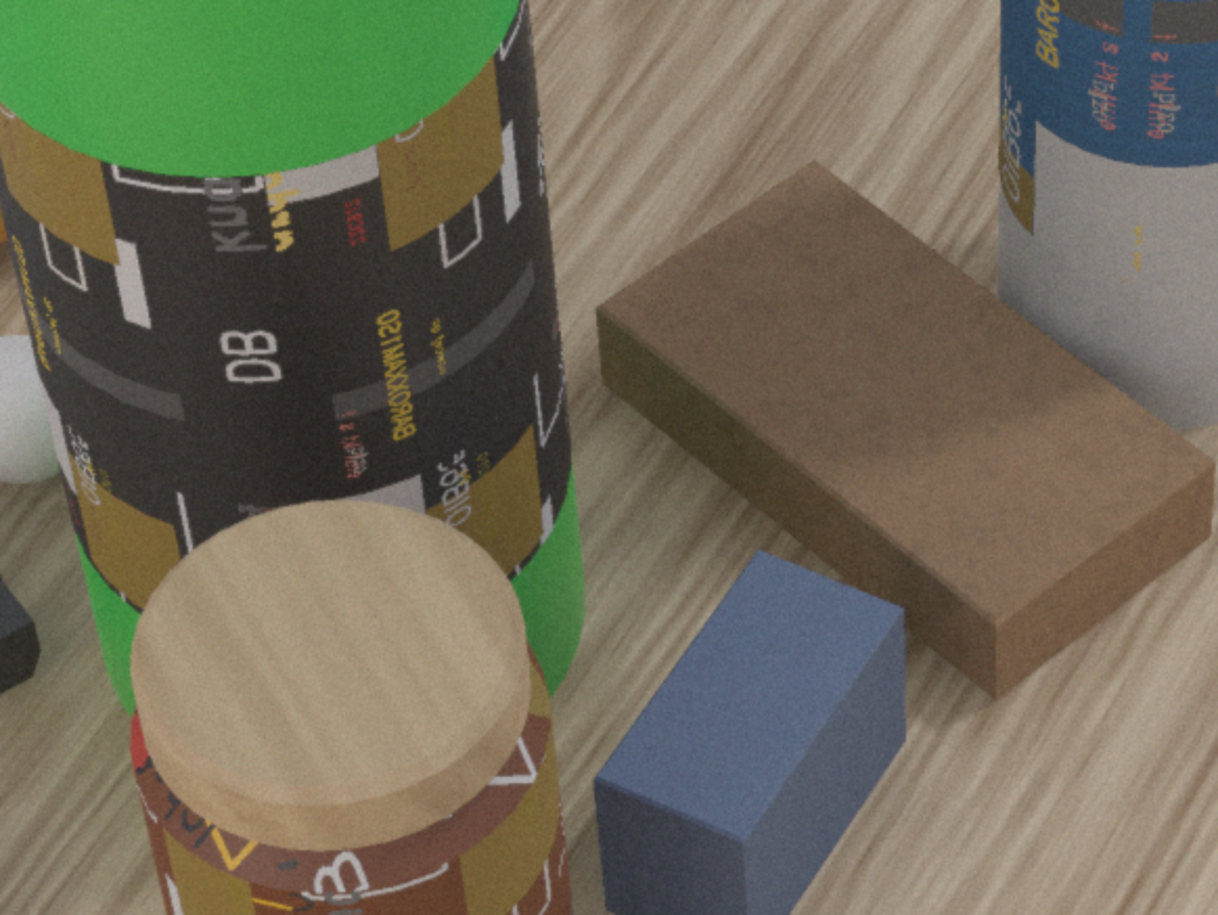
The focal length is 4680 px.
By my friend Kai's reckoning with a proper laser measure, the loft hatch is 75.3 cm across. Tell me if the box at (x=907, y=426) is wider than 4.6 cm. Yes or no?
Yes
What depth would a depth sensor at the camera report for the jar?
Approx. 69.2 cm
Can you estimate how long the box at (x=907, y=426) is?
Approx. 10.9 cm
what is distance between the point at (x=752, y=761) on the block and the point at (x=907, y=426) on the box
Approx. 9.4 cm
